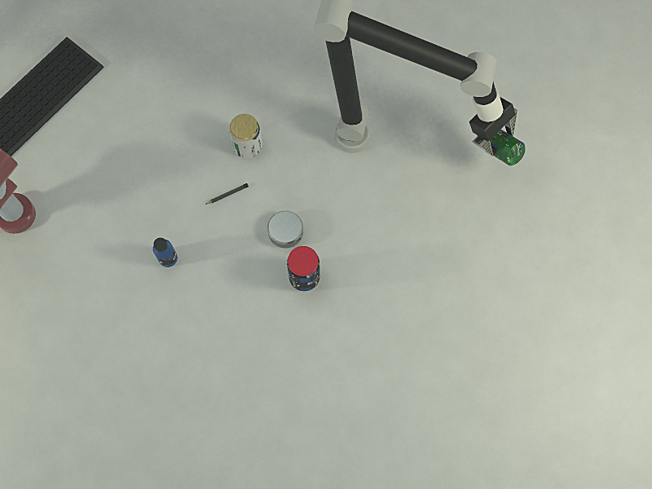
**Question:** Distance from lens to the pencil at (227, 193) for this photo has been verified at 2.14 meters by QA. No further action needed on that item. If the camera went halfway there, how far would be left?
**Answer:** 1.07 meters

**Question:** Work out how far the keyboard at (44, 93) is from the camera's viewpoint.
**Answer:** About 2.22 meters

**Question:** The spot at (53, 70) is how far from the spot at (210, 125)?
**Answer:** About 0.43 meters

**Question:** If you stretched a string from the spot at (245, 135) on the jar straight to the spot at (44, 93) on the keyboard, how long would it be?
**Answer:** About 0.55 meters

